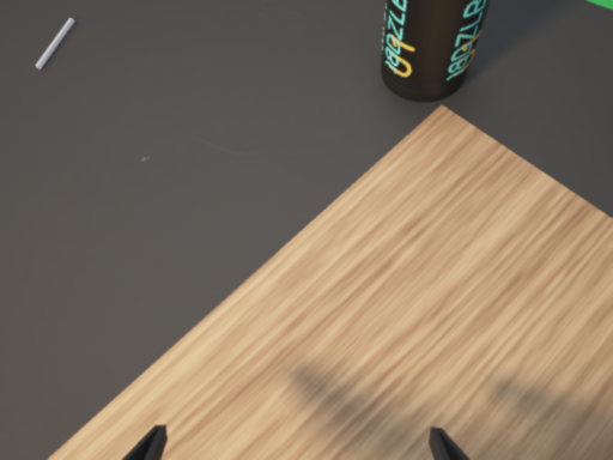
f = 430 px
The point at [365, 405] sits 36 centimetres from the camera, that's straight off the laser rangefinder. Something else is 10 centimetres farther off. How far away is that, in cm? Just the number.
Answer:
46
